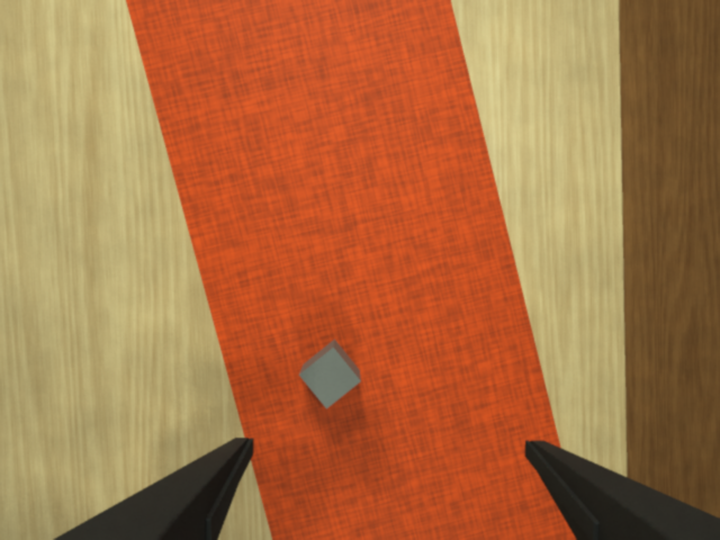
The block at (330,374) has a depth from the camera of 28.2 centimeters.
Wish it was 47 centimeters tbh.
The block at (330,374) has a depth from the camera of 28.2 centimeters.
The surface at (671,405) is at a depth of 112.4 centimeters.
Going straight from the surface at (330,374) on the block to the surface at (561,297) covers 17.5 centimeters.
